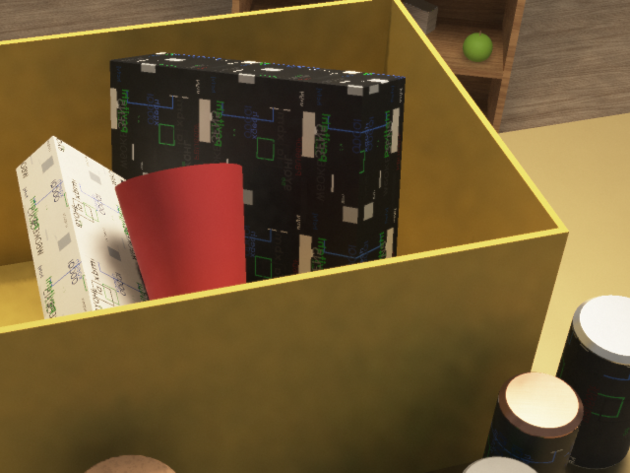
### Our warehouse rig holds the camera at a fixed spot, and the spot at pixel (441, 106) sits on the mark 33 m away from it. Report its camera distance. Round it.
About 33 inches, going by the photo. Is 33 m a typo?

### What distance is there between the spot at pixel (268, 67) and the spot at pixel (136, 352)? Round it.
Approx. 10 inches.

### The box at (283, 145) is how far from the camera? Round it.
Approx. 30 inches.

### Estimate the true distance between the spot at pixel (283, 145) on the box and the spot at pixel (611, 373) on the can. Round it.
Approx. 11 inches.

